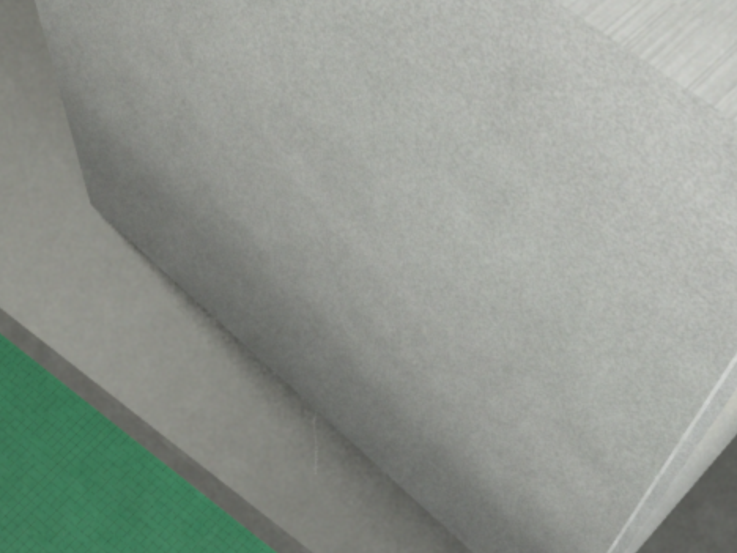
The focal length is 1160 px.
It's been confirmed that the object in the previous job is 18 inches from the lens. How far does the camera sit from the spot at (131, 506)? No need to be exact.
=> Approx. 49 inches
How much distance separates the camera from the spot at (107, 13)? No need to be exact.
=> Approx. 15 inches
